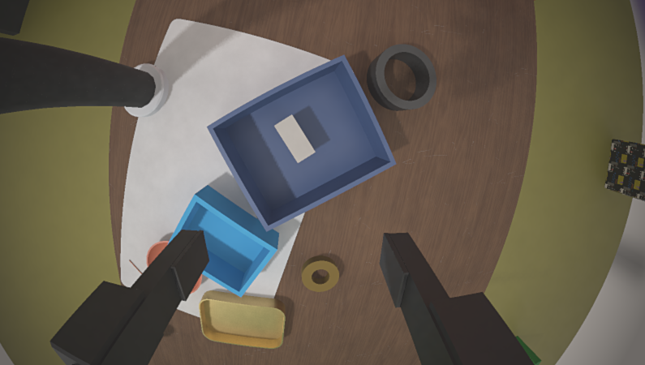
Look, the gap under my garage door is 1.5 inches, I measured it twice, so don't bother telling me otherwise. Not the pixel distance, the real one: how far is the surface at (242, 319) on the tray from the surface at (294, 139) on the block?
14.7 inches

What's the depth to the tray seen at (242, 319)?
17.9 inches

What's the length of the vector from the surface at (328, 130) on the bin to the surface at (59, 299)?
90.9 inches

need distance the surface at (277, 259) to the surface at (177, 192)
8.2 inches

